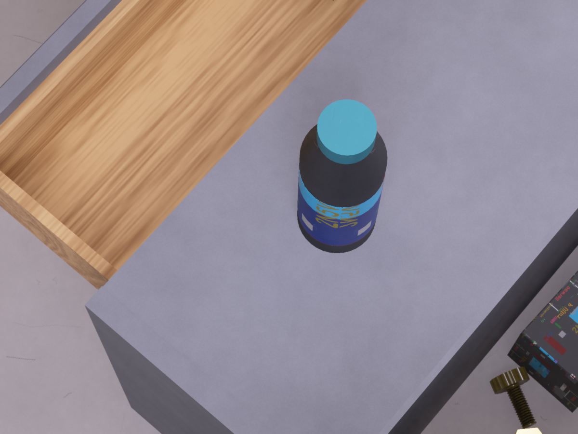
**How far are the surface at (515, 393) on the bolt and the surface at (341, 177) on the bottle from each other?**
Around 17.2 in.

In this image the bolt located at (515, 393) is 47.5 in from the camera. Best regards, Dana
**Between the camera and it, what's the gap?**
You said it's 47.5 in.

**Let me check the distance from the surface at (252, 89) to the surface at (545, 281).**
It comes to 11.8 in.

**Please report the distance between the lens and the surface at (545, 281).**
That's 48 in.

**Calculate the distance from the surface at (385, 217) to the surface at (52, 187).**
It comes to 9.3 in.

